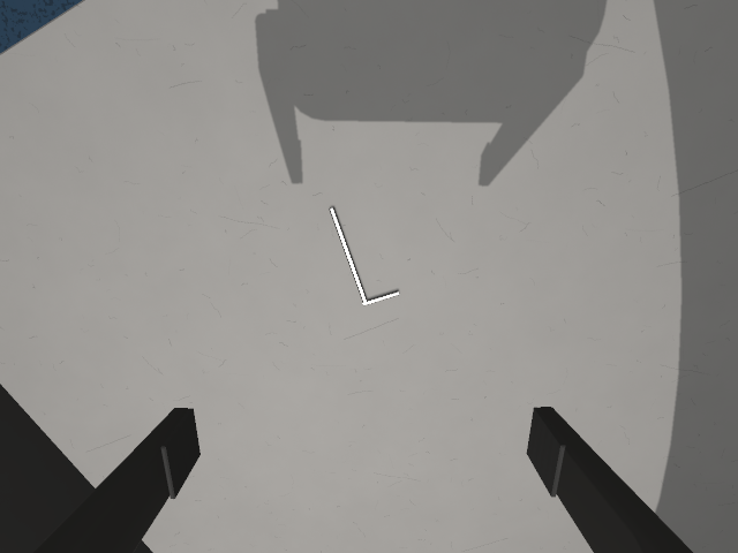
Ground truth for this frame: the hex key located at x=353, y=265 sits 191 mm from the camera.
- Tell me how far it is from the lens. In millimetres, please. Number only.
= 191
